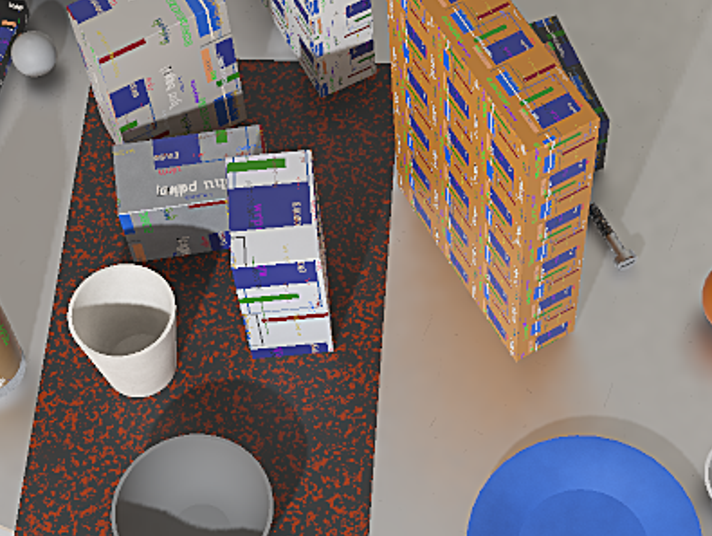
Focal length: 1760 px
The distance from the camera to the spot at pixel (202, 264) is 147 cm.
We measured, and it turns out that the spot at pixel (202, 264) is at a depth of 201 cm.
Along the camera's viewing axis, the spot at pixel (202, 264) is 201 cm out.
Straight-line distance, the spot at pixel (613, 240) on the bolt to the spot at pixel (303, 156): 39 cm.
